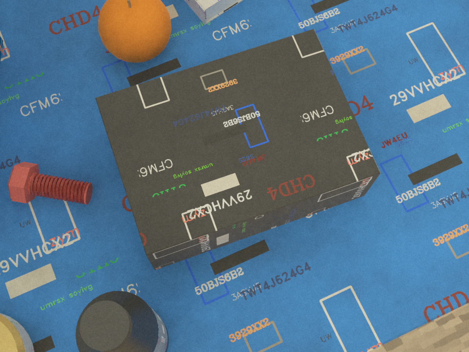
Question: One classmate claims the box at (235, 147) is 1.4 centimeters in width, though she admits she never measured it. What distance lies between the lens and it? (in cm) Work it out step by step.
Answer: Real size ~ 19.3 cm
Edges: (123, 184), (350, 108)
Size in the image = sqrt((350 - 123)**2 + (184 - 108)**2) = 239 px
Focal length ~ 620 px
Distance = focal length * real size / size in the image = 620 * 19.3 / 239 = 50.1 cm
